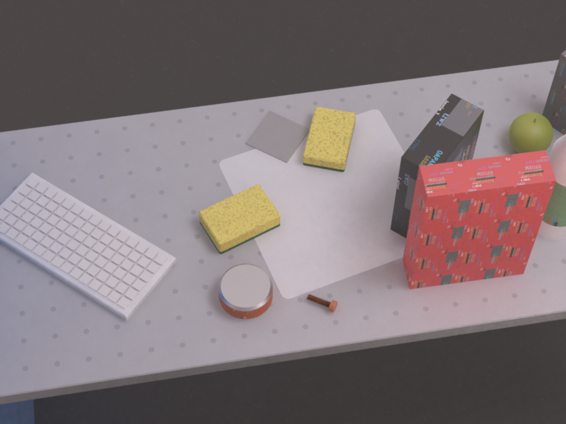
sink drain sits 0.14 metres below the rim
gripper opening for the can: 0.08 metres
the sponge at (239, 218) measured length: 0.12 metres
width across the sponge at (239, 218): 0.08 metres
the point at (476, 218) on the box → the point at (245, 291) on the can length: 0.37 metres
